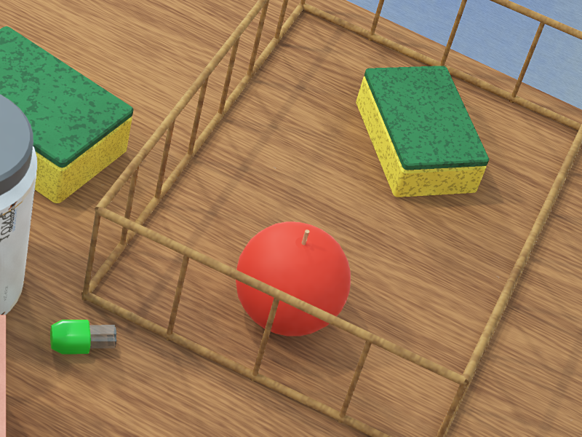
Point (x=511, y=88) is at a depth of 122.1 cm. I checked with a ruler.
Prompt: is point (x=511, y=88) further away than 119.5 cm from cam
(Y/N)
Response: Y.

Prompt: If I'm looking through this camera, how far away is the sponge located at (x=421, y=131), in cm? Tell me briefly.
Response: 111.6 cm from the camera.

